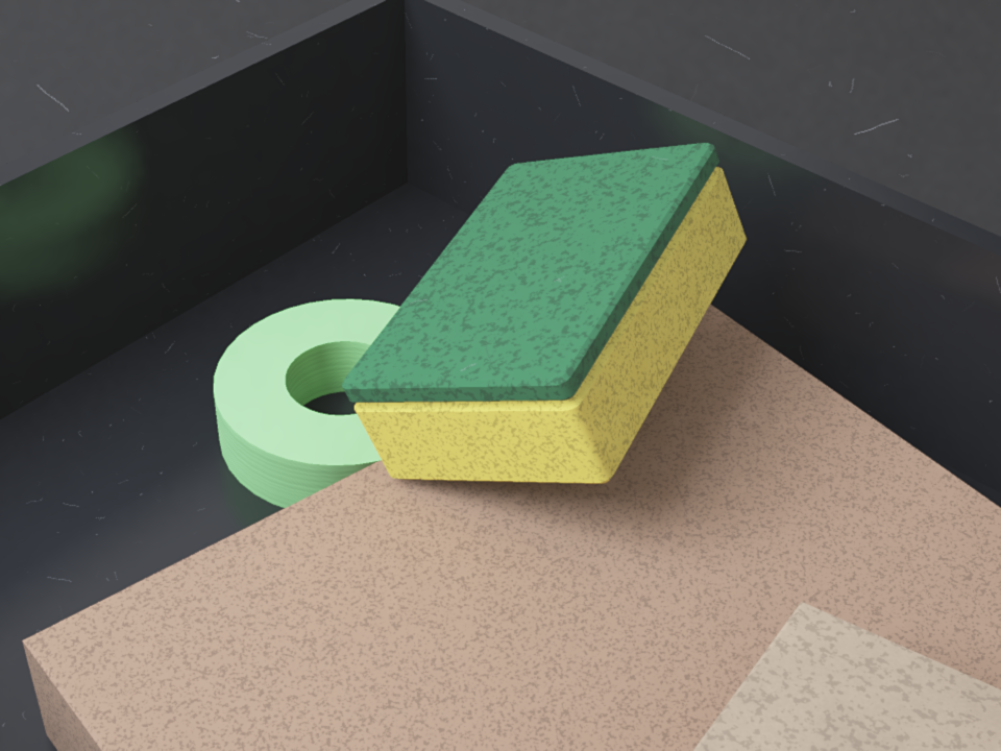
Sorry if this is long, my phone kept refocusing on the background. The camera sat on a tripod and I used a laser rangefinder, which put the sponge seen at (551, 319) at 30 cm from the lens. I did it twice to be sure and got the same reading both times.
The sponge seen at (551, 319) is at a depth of 30 cm.
